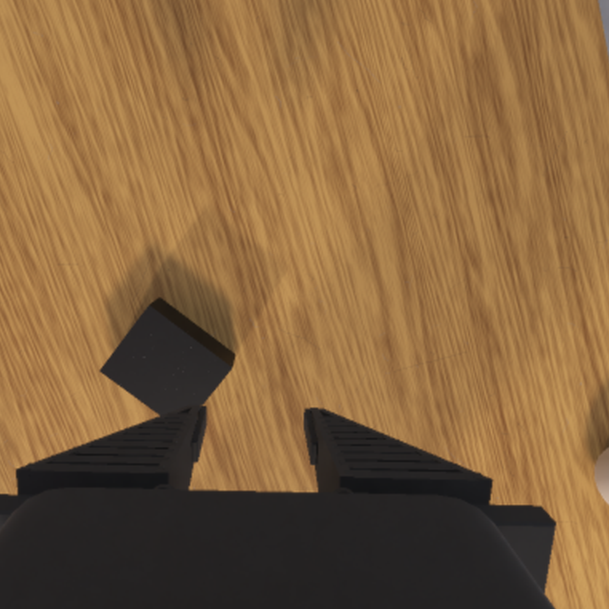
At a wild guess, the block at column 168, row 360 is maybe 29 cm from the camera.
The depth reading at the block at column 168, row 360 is 21.2 cm.
